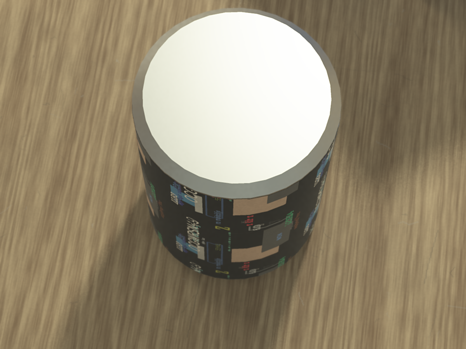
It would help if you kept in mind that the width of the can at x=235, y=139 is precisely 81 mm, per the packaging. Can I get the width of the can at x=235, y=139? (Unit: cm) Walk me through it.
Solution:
Physical span ≈ 8.1 cm (your figure)
There's nothing to calculate: the width is 8.1 cm.
